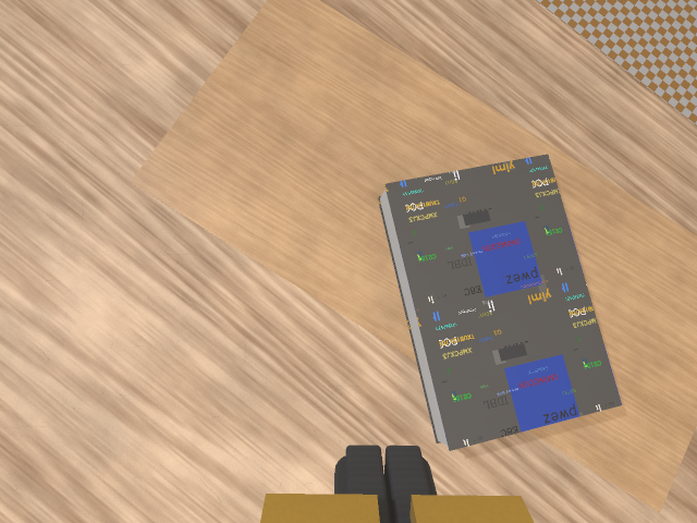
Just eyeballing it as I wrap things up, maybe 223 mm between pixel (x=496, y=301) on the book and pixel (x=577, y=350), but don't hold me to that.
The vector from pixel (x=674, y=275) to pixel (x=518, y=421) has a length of 199 mm.
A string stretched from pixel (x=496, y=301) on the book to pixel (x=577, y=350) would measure 71 mm.
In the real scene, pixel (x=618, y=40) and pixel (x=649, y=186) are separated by 1086 mm, point to point.
